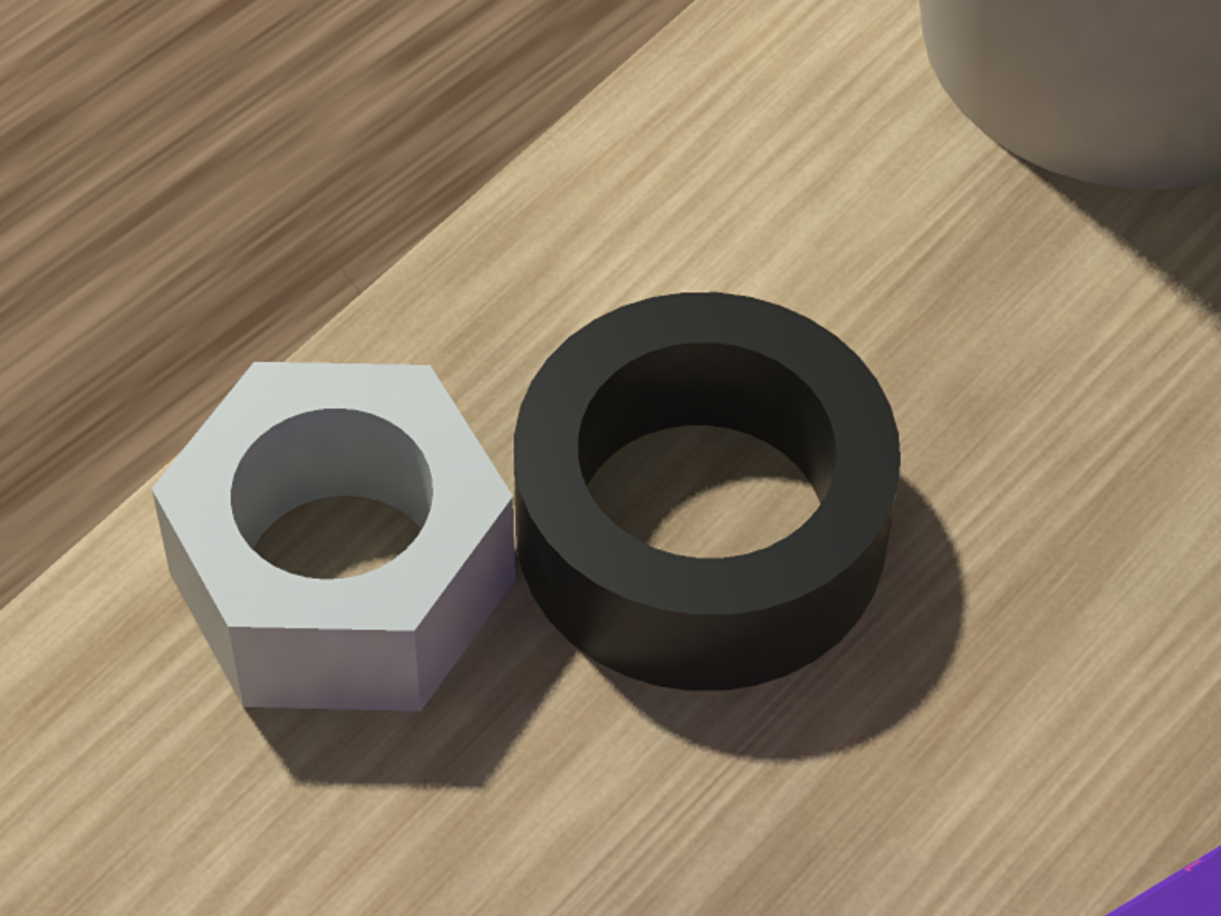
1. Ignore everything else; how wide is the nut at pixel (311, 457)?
0.043 metres
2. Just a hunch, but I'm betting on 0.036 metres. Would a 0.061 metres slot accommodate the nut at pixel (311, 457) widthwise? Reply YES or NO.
YES
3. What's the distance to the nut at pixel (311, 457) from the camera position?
0.382 metres
